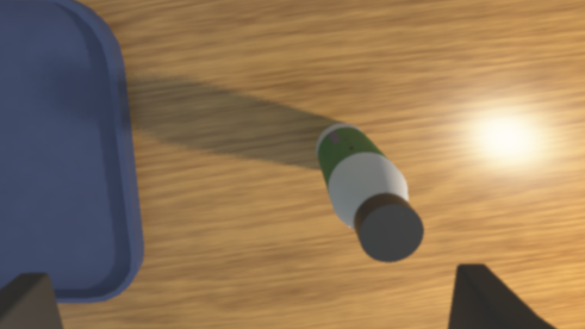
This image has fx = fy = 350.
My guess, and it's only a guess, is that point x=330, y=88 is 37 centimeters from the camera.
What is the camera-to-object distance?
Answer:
It's 27.4 centimeters away.
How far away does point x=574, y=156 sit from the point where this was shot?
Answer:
About 29.9 centimeters.
